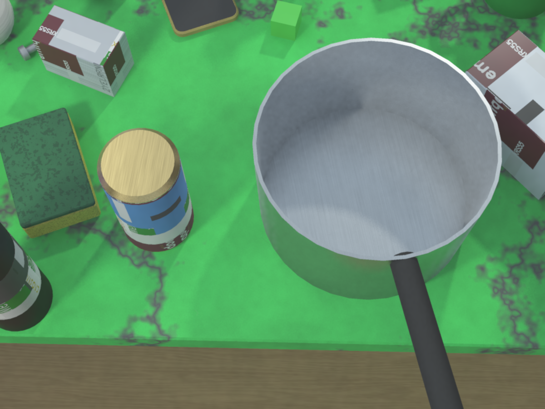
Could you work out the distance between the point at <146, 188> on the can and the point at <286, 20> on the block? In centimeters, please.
26.8
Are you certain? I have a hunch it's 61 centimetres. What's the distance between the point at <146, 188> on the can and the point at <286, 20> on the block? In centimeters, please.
26.8
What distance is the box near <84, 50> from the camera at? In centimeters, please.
77.5
